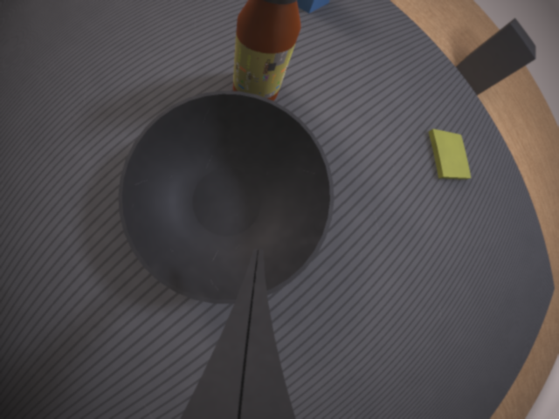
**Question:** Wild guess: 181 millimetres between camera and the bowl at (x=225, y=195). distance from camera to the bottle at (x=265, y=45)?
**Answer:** The depth is 142 millimetres.

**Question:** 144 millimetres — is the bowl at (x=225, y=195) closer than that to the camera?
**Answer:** No.

